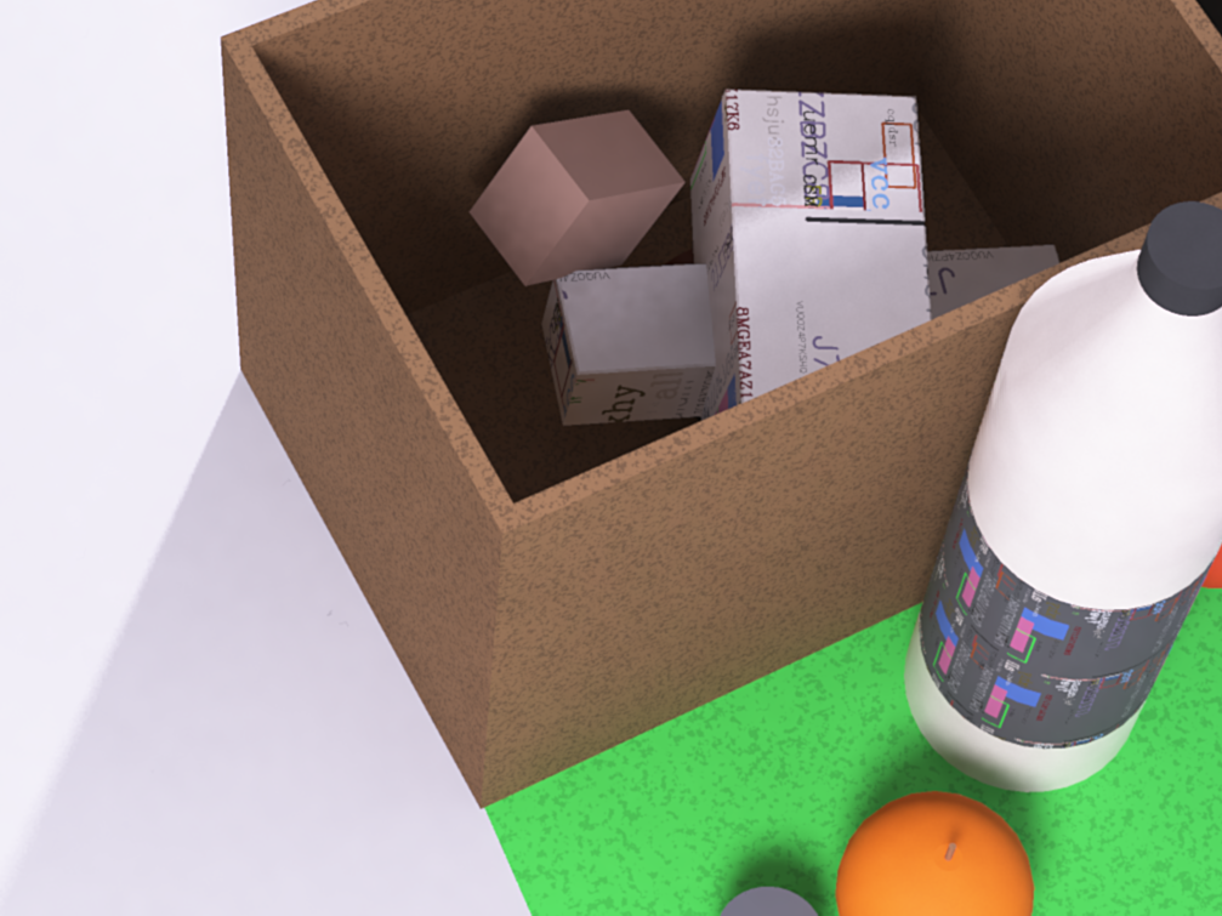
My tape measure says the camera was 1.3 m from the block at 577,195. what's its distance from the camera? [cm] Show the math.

Distance from the camera = 130.0 cm (from the question)
So the depth is 130.0 cm.
